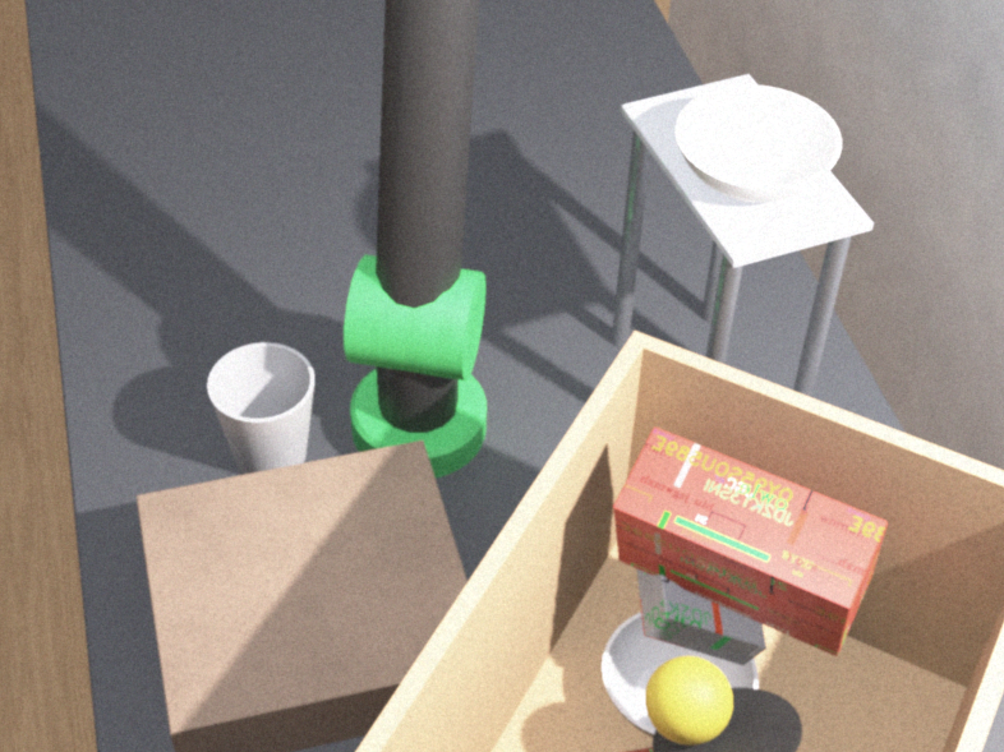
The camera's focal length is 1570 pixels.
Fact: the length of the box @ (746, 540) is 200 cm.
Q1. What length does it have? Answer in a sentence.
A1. It looks closer to 16.4 cm, so I'd double-check that 200 cm.

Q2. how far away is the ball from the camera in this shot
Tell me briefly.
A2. About 99.6 cm from the camera.

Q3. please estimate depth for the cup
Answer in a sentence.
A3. It's about 129.2 cm away.

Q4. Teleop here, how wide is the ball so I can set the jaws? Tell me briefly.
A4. Something like 5.5 cm.

